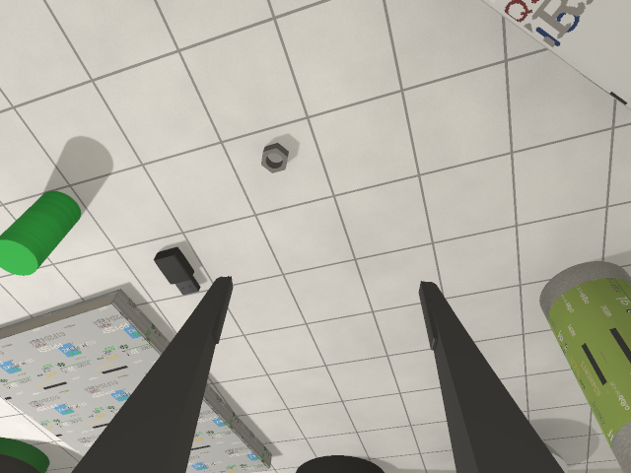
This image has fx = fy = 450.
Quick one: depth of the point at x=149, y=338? Roughly 30.9 cm
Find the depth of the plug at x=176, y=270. Roughly 27.4 cm
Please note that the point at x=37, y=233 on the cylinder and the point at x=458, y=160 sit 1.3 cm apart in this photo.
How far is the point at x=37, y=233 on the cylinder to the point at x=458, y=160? 1.3 cm can't be right. It looks like about 22 cm.
